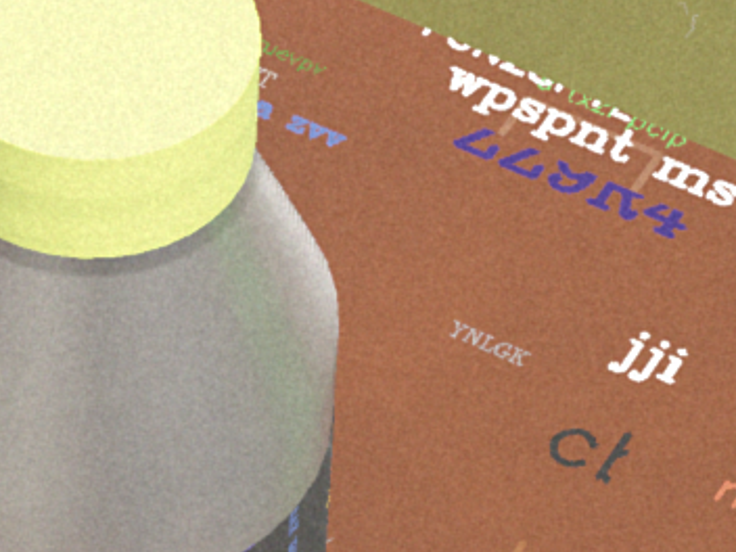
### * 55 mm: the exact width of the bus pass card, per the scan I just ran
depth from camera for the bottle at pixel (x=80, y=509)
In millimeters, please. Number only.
720

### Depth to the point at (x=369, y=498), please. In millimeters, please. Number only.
834

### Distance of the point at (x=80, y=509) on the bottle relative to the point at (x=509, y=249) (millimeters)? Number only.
146

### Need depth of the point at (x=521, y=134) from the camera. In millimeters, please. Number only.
869

